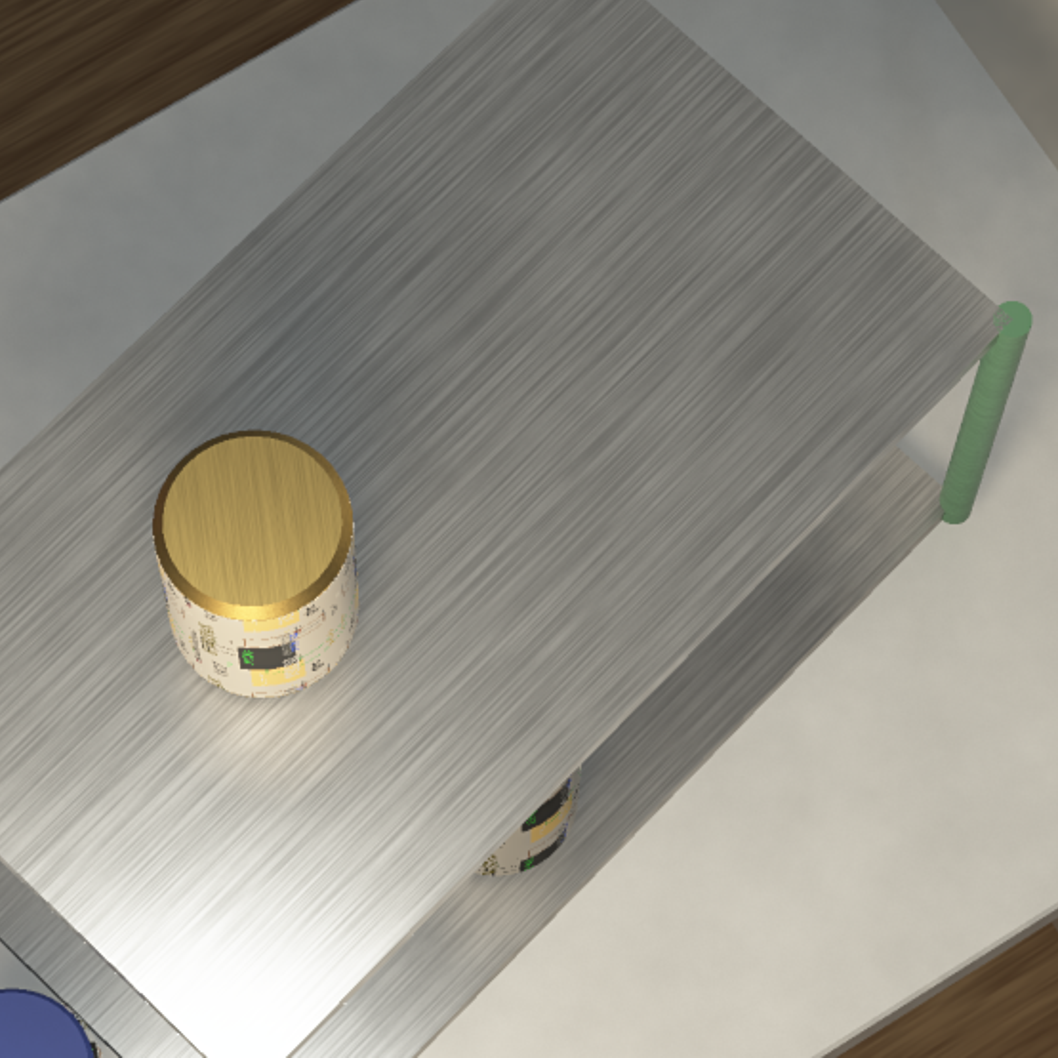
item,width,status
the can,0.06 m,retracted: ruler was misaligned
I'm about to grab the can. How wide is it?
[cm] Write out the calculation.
Depth ≈ 170.8 cm
Edges: (160, 573), (355, 555)
Span in pixels = √((355 - 160)² + (573 - 555)²) = 196 px
Focal length ≈ 4650 px
Actual span = depth · span in pixels / focal length = 170.8 · 196 / 4650 = 7.2 cm
